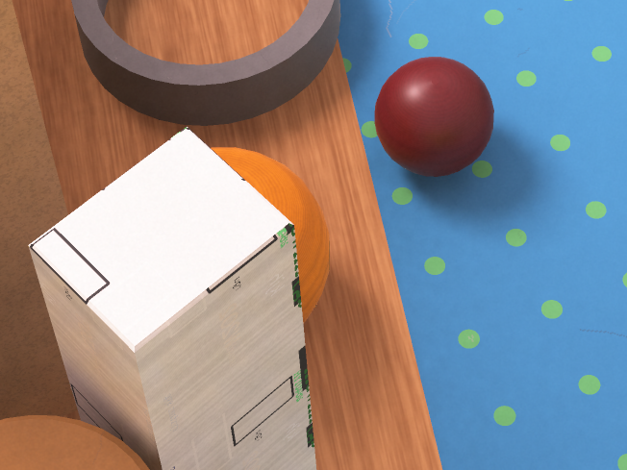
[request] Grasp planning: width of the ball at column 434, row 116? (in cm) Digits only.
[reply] 3.9
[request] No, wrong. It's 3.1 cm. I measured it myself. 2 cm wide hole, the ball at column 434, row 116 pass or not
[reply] no
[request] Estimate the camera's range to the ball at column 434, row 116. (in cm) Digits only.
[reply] 51.6
